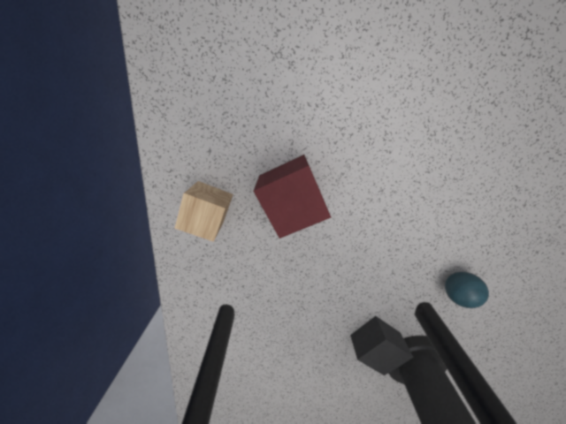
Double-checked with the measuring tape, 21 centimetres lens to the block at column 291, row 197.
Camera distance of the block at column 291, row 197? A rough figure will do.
21 centimetres
